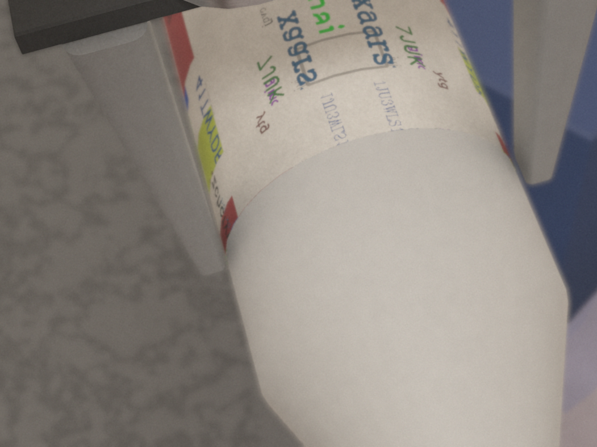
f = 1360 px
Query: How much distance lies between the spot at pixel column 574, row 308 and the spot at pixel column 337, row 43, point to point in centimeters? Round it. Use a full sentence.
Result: Between the spot at pixel column 574, row 308 and the spot at pixel column 337, row 43, the distance is 108 cm.
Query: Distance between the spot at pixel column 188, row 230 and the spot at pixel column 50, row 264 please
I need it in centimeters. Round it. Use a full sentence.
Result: The distance from the spot at pixel column 188, row 230 to the spot at pixel column 50, row 264 is 163 cm.
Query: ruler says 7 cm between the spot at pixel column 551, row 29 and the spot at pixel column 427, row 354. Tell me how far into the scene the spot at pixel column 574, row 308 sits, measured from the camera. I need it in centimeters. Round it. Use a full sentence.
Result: The spot at pixel column 574, row 308 sits 132 cm from the camera.
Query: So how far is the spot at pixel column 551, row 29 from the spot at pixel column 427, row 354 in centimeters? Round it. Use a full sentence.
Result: The Euclidean distance from the spot at pixel column 551, row 29 to the spot at pixel column 427, row 354 measures 7 cm.
